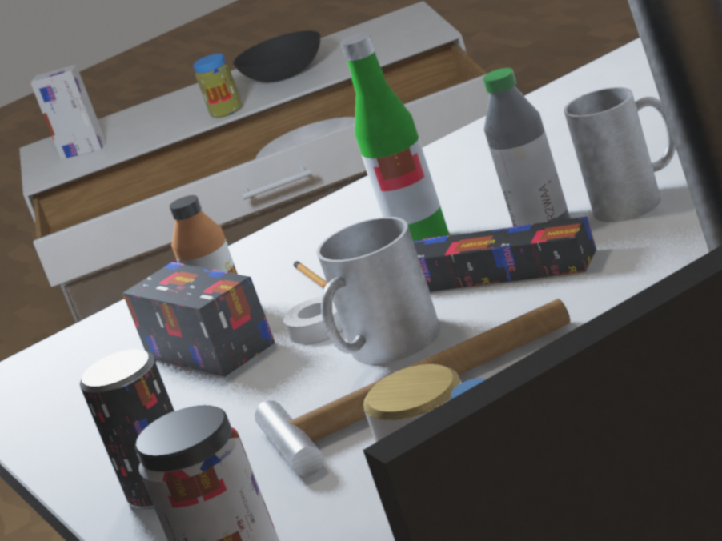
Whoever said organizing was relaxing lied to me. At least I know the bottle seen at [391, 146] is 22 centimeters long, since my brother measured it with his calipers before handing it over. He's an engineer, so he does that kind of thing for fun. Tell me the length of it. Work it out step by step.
Actual span = 22.0 cm (given)
So the length is 22.0 cm.
